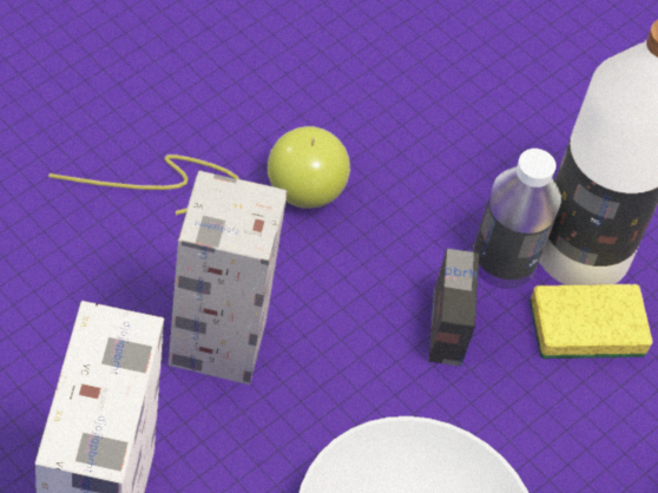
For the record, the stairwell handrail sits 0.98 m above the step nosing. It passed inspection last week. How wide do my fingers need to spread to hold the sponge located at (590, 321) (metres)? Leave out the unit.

0.06

